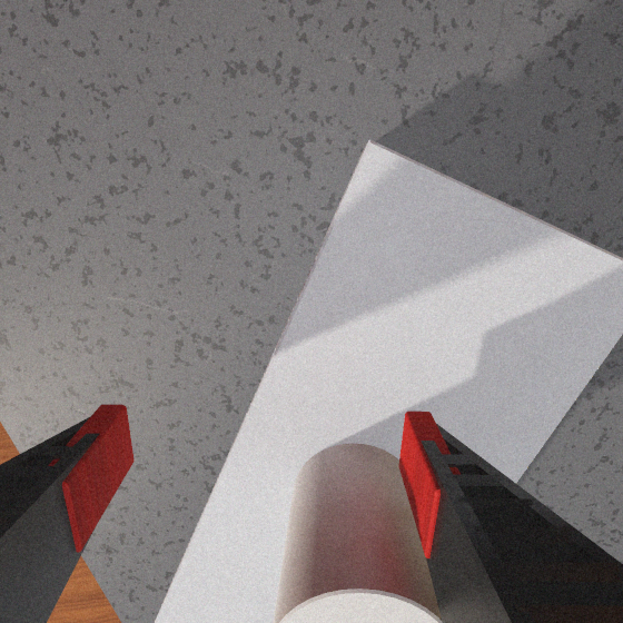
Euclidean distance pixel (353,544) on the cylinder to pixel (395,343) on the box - 5.8 centimetres
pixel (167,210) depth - 15.3 centimetres
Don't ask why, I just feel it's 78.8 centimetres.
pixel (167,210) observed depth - 15.3 centimetres
